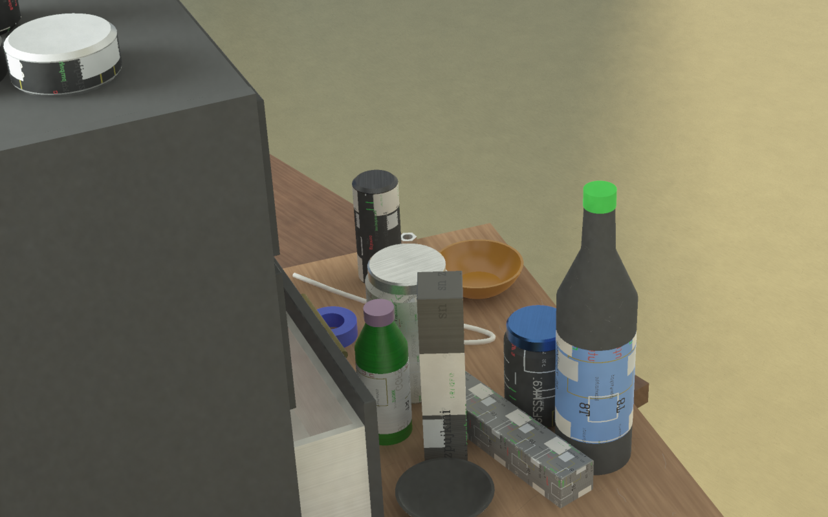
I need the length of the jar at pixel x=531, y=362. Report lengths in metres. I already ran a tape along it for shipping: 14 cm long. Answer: 0.14
